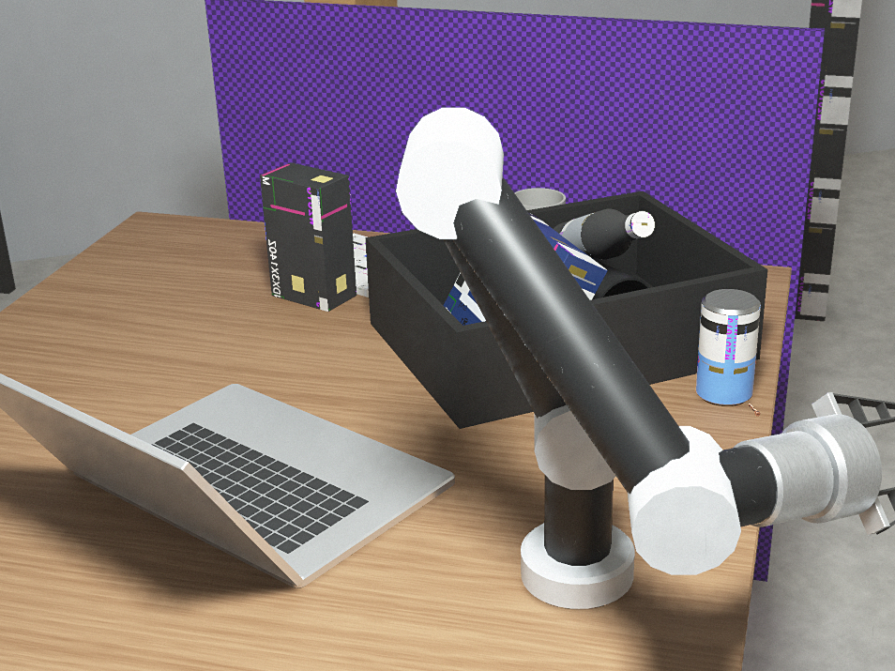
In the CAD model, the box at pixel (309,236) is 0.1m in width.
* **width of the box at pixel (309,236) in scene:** 0.1m
